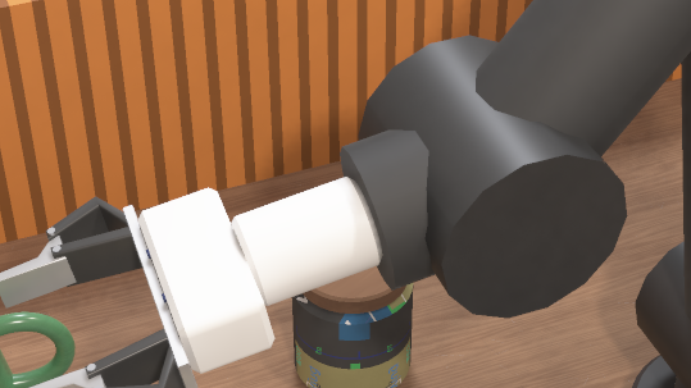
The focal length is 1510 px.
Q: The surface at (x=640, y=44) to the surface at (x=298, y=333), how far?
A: About 16.7 in.
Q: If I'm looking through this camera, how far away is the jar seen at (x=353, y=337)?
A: About 41.7 in.
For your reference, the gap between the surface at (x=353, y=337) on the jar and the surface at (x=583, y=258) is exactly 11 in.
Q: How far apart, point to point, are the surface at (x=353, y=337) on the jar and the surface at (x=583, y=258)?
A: 11 in.
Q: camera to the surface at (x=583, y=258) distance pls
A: About 28.9 in.
